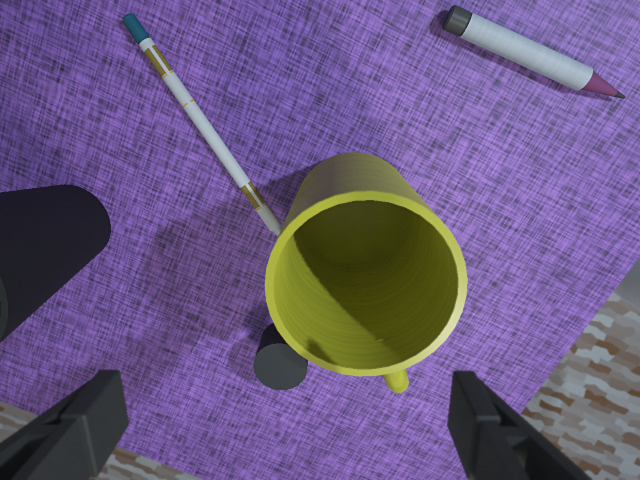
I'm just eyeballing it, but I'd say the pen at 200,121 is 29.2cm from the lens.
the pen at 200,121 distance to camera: 23.9cm
